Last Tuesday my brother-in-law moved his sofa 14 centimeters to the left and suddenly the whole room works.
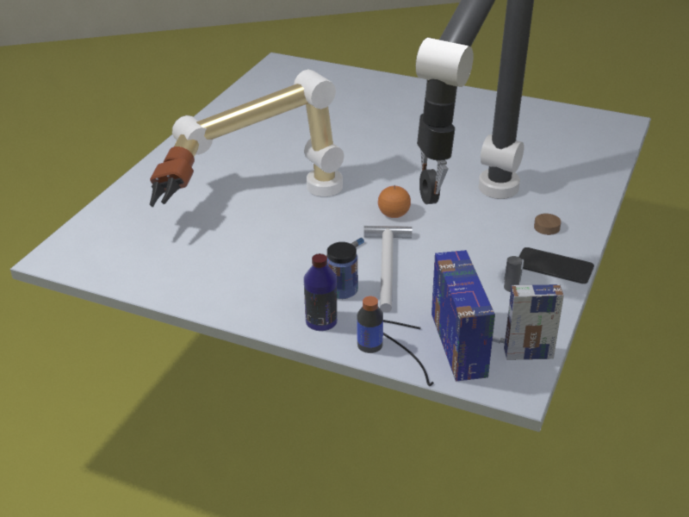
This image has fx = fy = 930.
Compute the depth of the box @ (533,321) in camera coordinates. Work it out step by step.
Physical size ~ 9.8 cm
Edge pixels: (508, 319), (558, 325)
Size in the image = sqrt((558 - 508)**2 + (325 - 319)**2) = 50 px
Distance from the camera = focal length * physical size / size in the image = 930 * 9.8 / 50 = 182.3 cm
